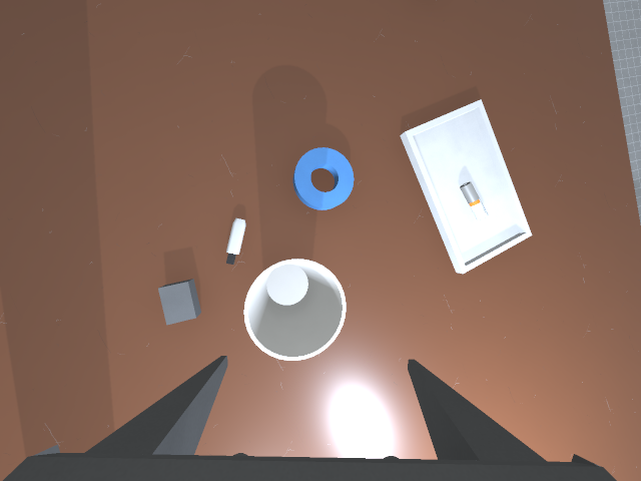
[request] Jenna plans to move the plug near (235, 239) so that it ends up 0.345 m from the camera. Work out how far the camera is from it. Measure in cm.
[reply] 28.2 centimeters.
